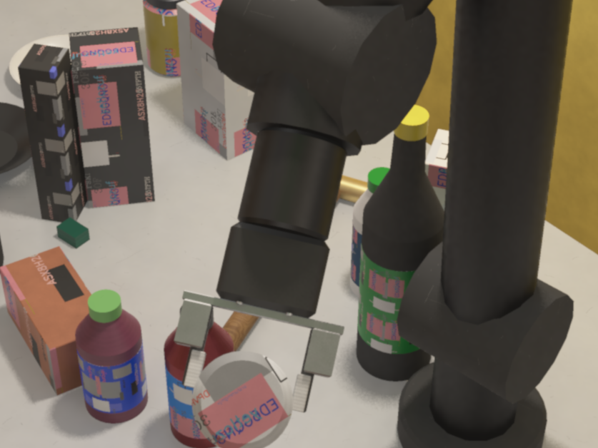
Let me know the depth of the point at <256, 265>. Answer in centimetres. 90.9
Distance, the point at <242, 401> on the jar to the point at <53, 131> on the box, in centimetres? 66.1
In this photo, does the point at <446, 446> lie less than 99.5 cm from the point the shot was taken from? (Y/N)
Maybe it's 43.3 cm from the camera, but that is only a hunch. N
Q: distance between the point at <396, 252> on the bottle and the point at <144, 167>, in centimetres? 39.4
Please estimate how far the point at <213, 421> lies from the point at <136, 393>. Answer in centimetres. 45.7
